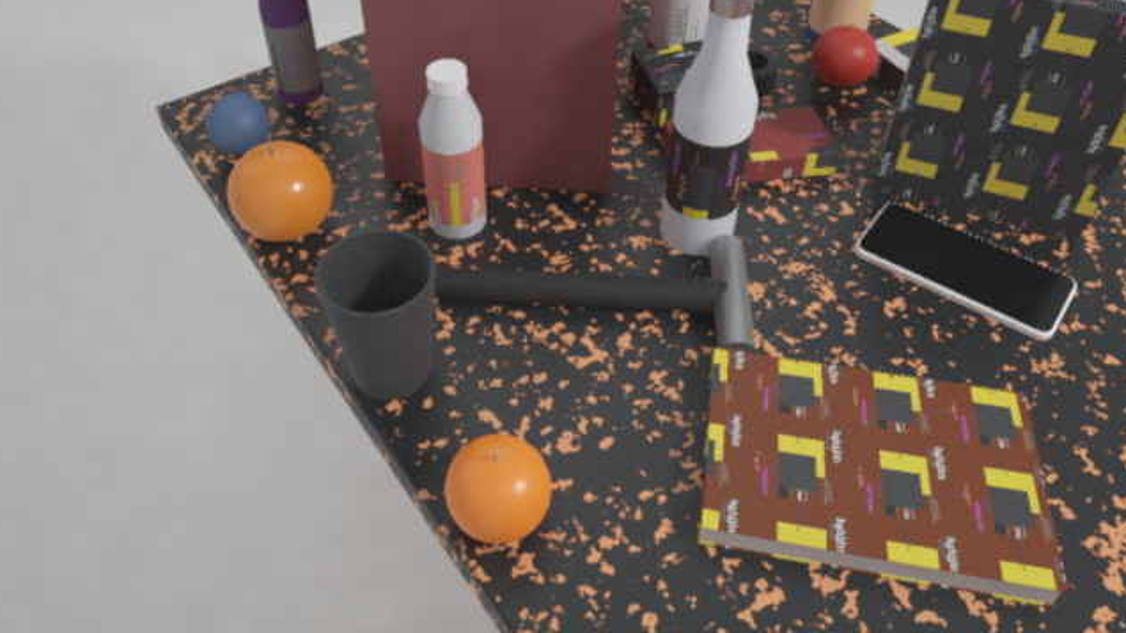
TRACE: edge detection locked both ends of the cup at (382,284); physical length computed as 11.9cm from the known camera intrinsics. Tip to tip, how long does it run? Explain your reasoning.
True span ~ 11.9 cm (as stated)
So the length is 11.9 cm.
